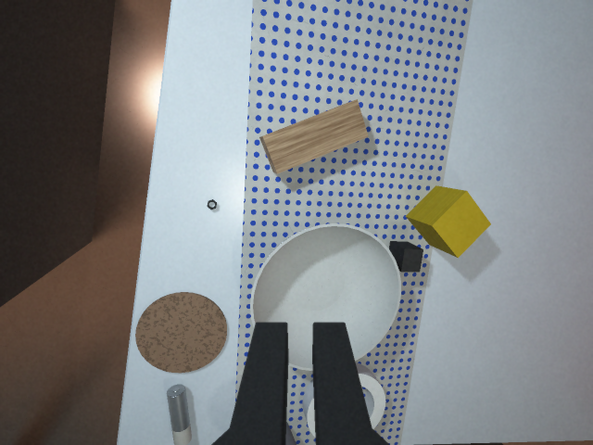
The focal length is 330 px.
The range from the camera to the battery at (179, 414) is 0.383 metres.
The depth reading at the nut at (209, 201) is 0.355 metres.
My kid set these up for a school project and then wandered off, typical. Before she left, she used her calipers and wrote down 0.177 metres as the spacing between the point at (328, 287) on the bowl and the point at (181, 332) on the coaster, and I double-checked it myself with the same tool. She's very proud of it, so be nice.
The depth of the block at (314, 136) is 0.334 metres.
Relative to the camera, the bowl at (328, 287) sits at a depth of 0.401 metres.
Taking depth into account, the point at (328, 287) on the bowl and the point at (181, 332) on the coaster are 0.177 metres apart.
